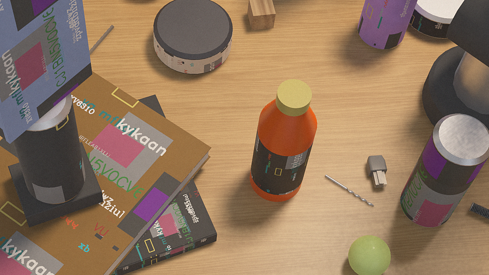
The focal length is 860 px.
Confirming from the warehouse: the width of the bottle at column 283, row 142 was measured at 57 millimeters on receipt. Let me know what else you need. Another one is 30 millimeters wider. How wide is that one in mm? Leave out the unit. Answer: 87
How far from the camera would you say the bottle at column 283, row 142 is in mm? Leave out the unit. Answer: 838
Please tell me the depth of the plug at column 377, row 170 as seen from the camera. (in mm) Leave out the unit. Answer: 956
